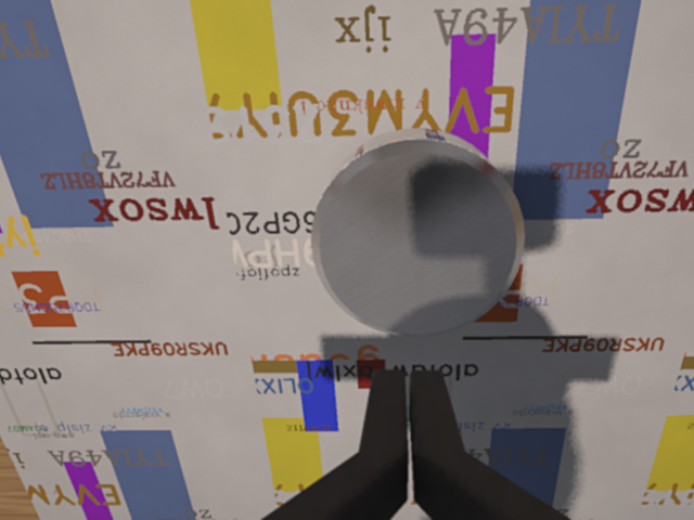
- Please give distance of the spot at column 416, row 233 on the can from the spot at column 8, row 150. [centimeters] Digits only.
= 18.3
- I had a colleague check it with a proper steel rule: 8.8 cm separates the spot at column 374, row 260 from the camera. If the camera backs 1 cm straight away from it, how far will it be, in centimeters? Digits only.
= 9.8
